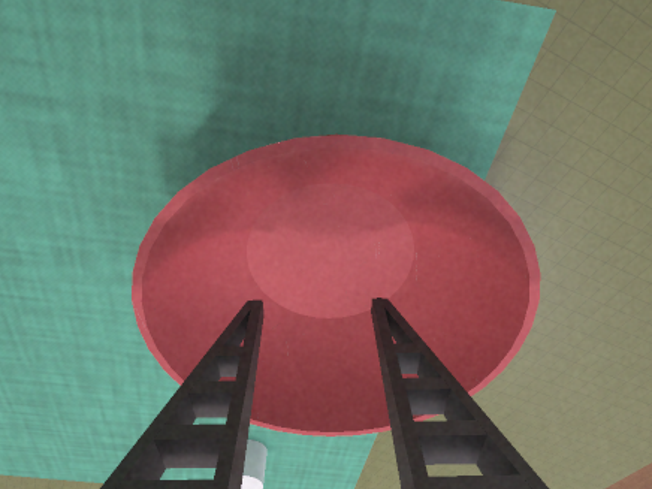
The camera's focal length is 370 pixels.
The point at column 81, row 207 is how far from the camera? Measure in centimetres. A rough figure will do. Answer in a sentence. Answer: The camera is 14 cm from the point at column 81, row 207.
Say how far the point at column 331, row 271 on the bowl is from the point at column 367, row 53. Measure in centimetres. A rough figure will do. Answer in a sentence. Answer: It comes to 8 cm.
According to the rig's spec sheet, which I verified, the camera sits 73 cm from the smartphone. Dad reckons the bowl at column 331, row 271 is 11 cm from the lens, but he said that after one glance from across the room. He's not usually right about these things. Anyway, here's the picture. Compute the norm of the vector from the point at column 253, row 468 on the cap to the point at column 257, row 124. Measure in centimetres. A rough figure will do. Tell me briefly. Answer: Roughly 20 cm.
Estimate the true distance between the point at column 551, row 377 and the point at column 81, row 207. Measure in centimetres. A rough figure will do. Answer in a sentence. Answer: I'd say 24 cm.
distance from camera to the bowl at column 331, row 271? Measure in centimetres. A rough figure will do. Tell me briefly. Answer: Estimated at 16 cm.
